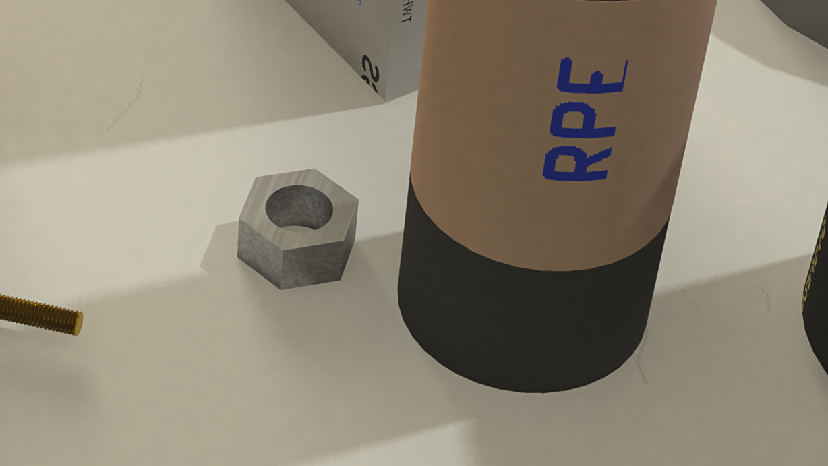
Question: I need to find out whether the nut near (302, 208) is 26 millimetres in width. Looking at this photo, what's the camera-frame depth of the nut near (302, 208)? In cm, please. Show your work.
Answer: Physical span ~ 2.8 cm
Edge pixels: (239, 226), (355, 232)
Apparent span = sqrt((355 - 239)**2 + (232 - 226)**2) = 116 px
Focal length ~ 2330 px
Depth = focal length * physical span / apparent span = 2330 * 2.8 / 116 = 56.2 cm
